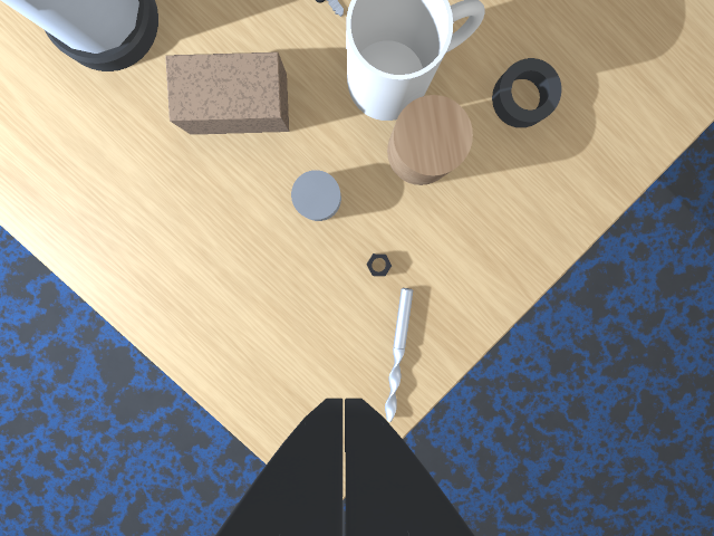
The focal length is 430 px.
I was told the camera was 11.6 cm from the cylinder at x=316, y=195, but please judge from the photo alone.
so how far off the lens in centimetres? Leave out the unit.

35

